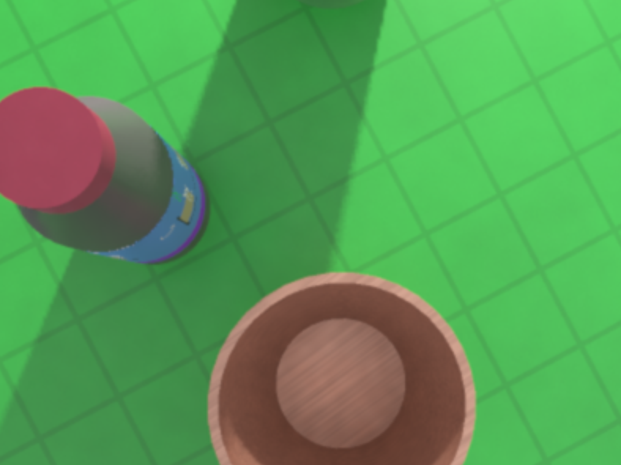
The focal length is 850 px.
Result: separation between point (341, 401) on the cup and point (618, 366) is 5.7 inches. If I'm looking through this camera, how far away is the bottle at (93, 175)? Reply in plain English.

10.7 inches.

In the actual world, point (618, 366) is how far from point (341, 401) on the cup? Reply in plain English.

5.7 inches

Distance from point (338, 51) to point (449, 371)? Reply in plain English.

It comes to 7.4 inches.

